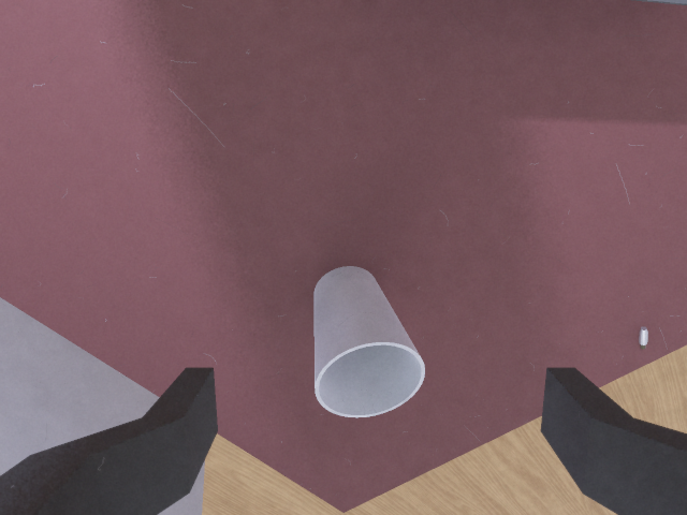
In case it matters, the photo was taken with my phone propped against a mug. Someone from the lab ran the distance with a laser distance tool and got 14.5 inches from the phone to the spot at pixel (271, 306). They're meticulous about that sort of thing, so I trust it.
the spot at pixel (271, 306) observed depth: 14.5 inches
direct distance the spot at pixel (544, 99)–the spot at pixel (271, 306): 9.3 inches
